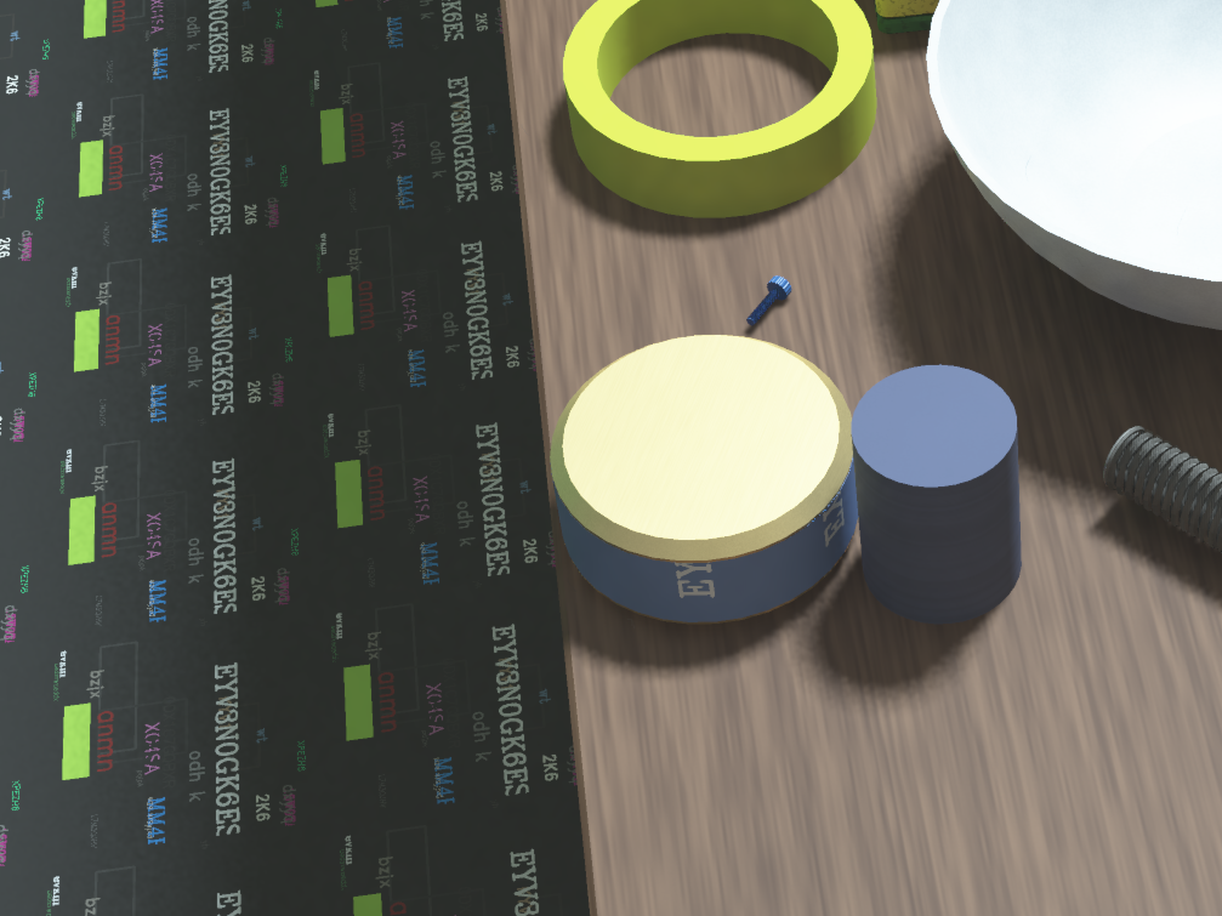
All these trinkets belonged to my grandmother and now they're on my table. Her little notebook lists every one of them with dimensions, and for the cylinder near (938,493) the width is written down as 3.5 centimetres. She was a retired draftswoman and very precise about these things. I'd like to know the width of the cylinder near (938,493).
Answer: 3.5 centimetres
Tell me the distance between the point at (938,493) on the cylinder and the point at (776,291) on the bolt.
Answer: Approx. 11.7 centimetres
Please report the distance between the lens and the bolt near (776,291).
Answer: Approx. 83.7 centimetres
